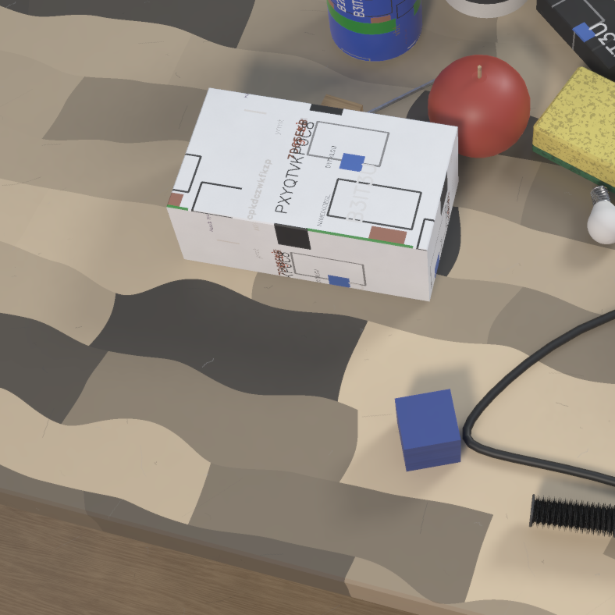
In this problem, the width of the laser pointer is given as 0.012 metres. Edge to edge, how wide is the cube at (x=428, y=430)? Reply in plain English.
The cube at (x=428, y=430) has a width of 0.034 metres.
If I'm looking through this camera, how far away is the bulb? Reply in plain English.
Seen from the camera, the bulb lies at a depth of 0.898 metres.
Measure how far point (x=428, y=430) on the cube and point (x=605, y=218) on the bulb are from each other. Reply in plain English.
The 3D distance between point (x=428, y=430) on the cube and point (x=605, y=218) on the bulb comes to 0.188 metres.
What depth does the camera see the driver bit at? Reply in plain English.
The driver bit has a depth from the camera of 0.976 metres.
